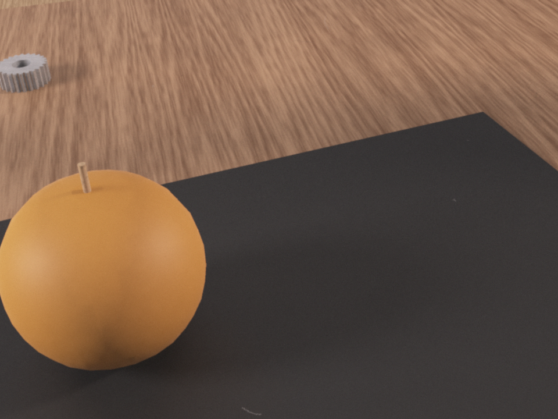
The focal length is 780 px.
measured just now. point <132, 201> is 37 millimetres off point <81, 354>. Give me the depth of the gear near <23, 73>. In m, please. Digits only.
0.331
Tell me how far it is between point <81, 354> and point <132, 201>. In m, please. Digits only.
0.037
